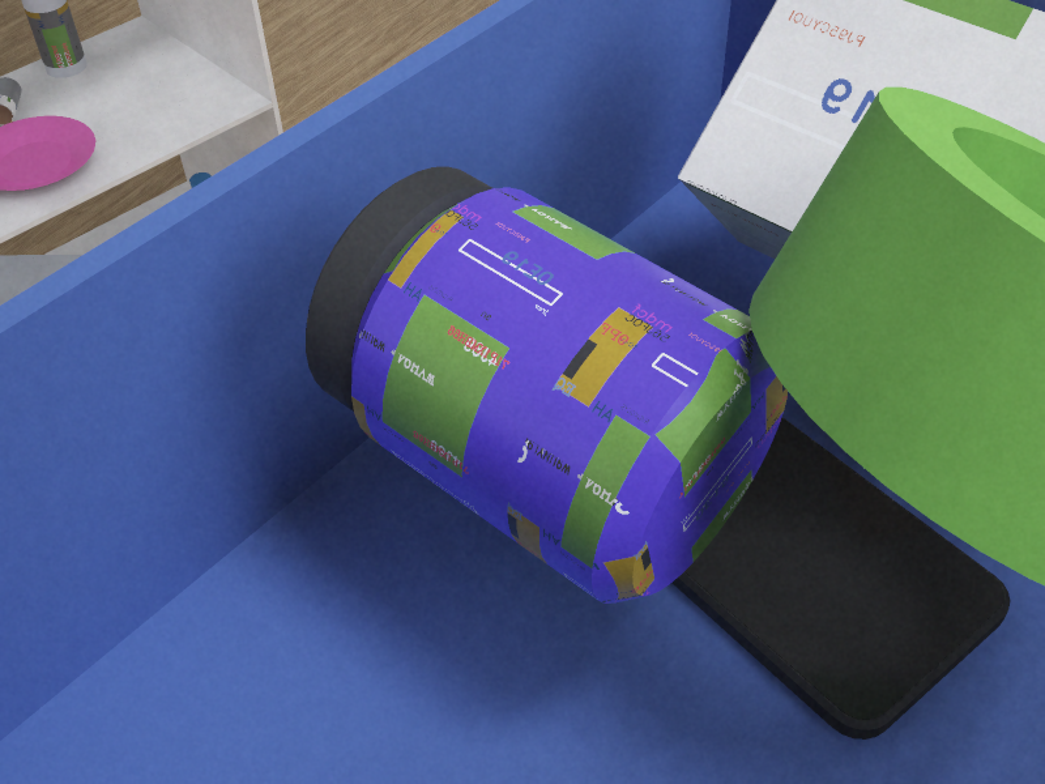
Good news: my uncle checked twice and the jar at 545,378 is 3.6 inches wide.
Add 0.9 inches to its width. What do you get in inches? 4.5 inches
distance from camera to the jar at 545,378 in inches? 13.3 inches
